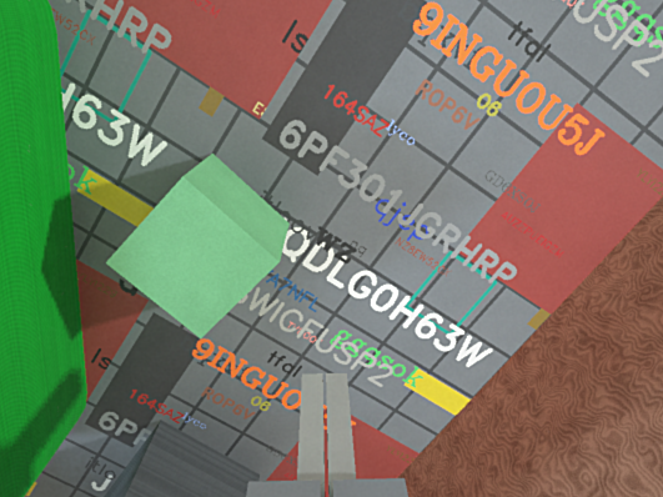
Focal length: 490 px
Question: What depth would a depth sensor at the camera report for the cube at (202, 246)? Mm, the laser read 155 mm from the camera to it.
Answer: 155 mm

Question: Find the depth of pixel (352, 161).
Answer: ~185 mm

